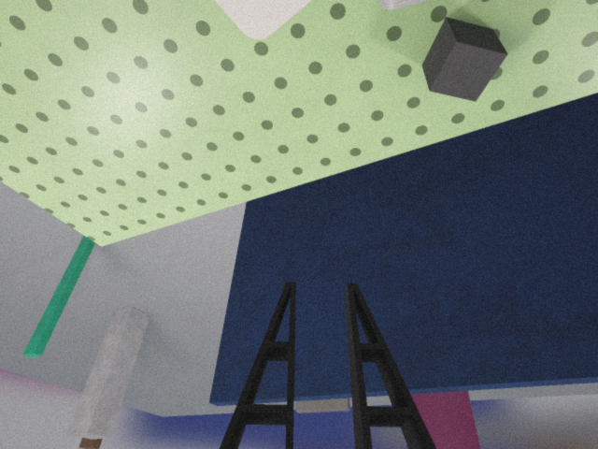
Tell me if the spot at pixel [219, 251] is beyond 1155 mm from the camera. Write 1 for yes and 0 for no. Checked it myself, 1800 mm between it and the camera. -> 1
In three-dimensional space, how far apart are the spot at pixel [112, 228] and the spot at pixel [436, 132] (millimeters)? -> 318
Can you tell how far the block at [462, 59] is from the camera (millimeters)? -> 190
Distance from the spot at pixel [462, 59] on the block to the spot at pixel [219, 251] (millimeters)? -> 1693
